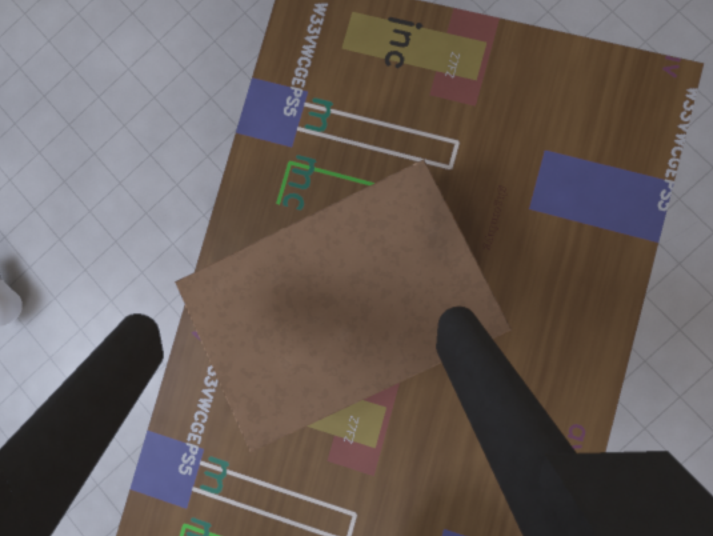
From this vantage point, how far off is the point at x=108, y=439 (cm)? 10.4 centimeters
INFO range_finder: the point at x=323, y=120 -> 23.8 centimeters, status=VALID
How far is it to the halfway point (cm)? 11.9 centimeters
